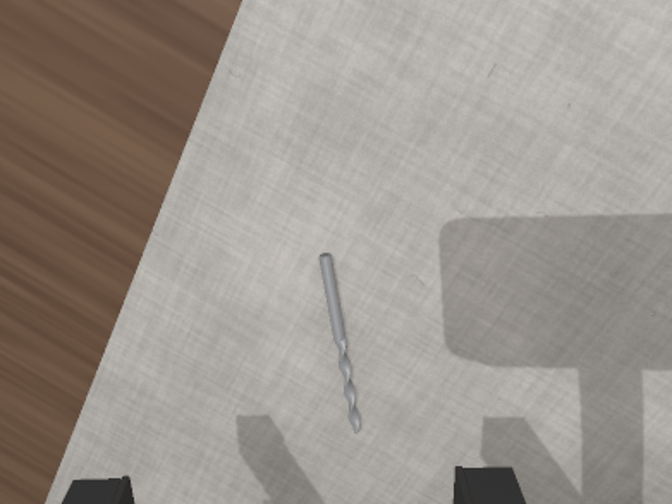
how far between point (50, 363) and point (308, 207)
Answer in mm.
116
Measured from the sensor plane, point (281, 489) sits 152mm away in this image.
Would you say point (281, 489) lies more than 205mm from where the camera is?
nope
